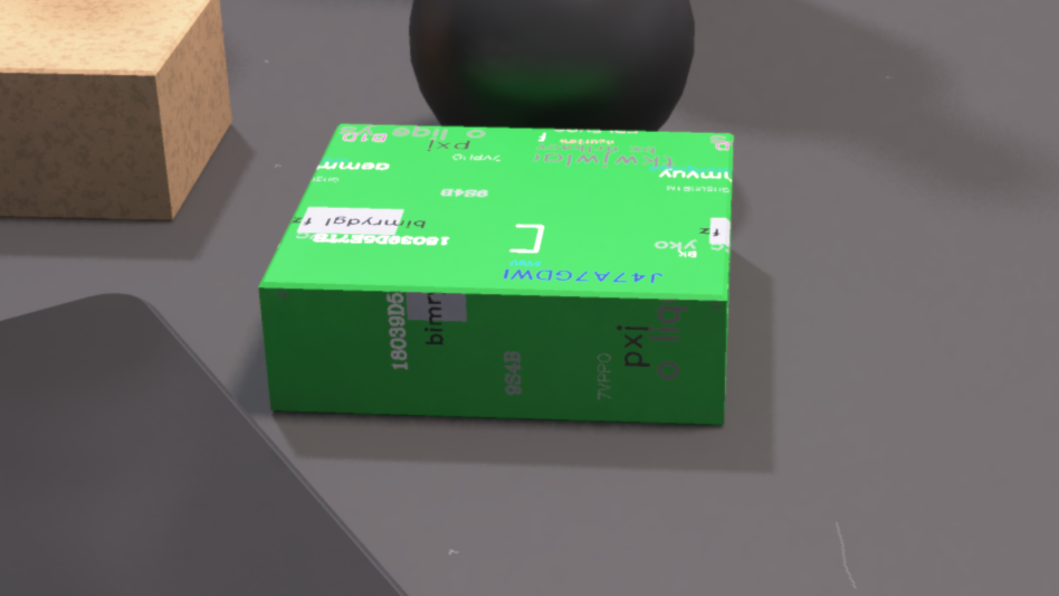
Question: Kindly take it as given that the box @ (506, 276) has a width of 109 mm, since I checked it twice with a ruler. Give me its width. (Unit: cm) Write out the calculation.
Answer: Actual size = 10.9 cm (your figure)
So the width is 10.9 cm.
